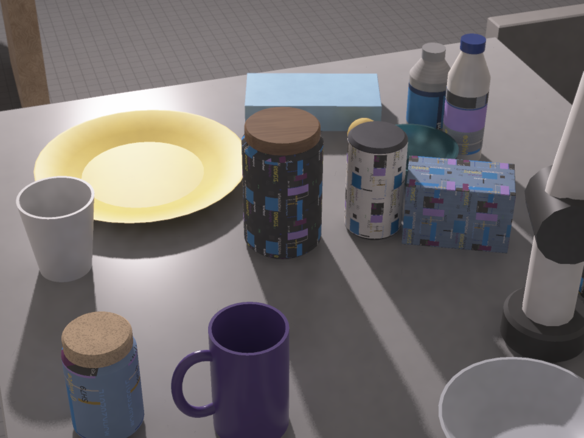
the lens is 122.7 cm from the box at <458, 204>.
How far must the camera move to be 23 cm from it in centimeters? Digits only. 99.7
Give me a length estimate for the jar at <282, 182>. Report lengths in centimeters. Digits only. 17.8
